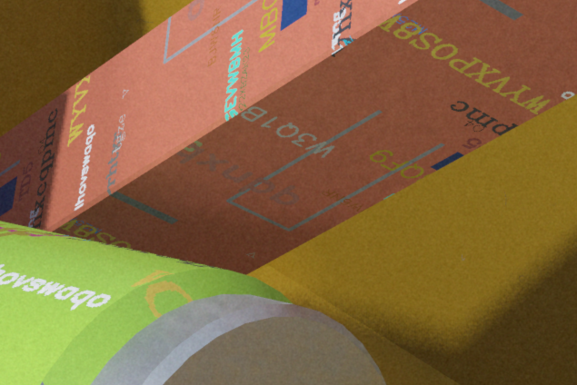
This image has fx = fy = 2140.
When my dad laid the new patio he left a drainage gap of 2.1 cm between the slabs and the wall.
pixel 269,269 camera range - 68.2 cm.
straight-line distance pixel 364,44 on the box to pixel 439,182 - 19.9 cm.
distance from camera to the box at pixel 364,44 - 40.7 cm.
